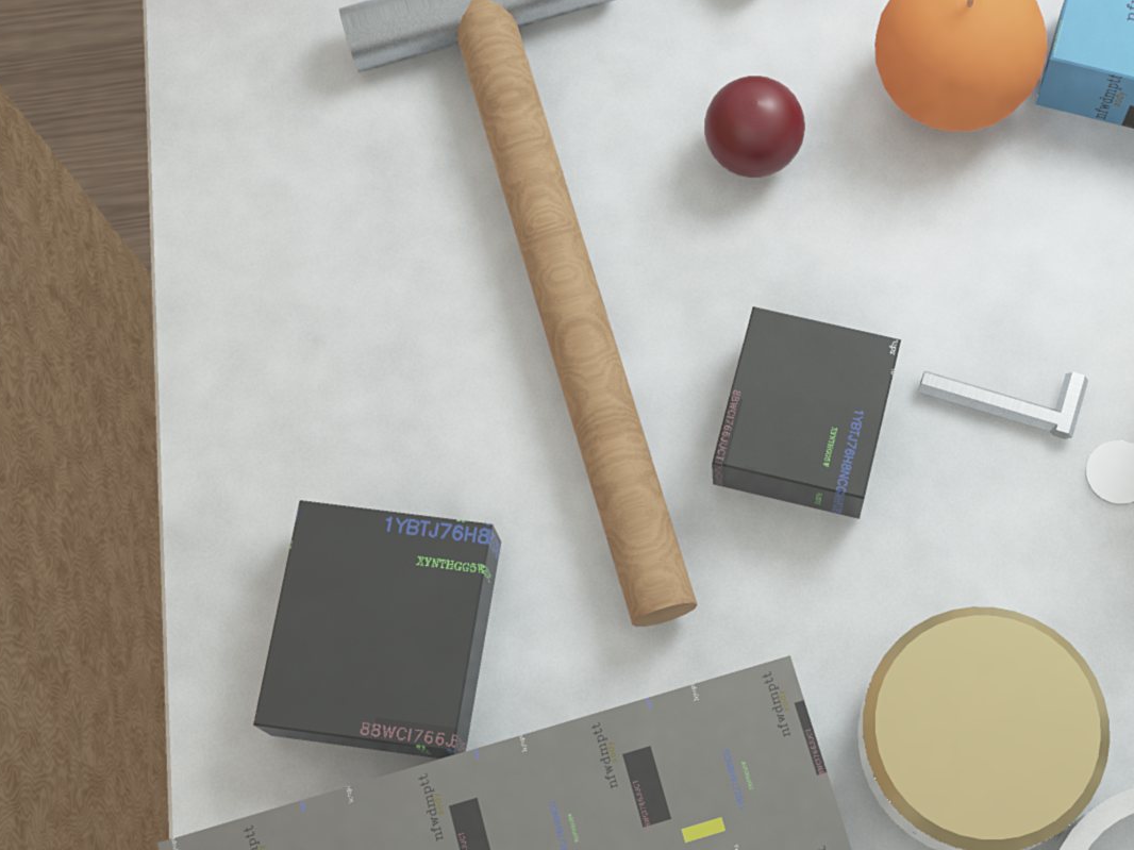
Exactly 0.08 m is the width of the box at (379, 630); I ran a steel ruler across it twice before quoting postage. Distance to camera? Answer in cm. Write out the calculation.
Physical size: about 8.0 cm (as stated)
Endpoints: (276, 612), (483, 647)
Apparent size = sqrt((483 - 276)^2 + (647 - 612)^2) = 210 px
Focal length: about 1820 px
Distance from the camera = focal length * physical size / apparent size = 1820 * 8.0 / 210 = 69.3 cm
